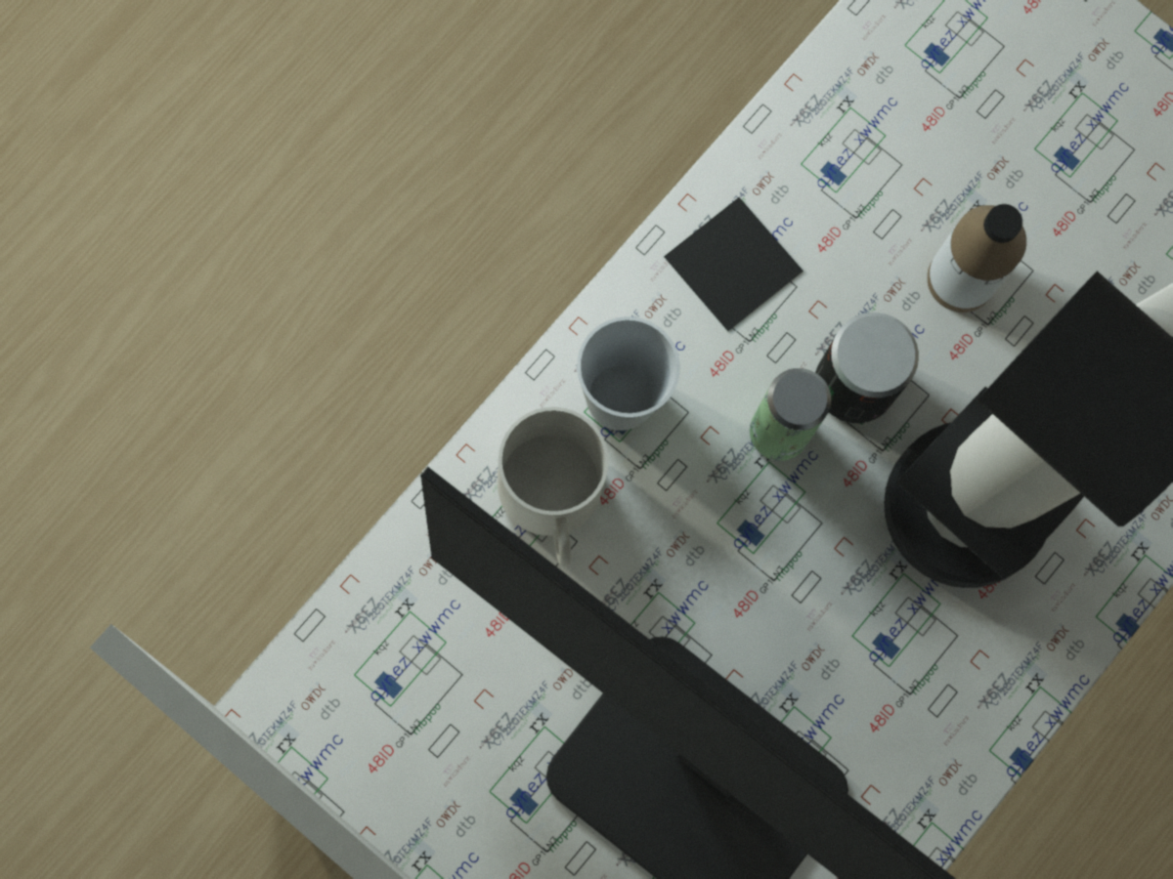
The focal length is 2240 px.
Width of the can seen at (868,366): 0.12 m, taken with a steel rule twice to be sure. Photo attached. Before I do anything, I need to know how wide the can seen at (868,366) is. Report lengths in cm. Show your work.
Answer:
True size ~ 12.0 cm (your figure)
There's nothing to calculate: the width is 12.0 cm.
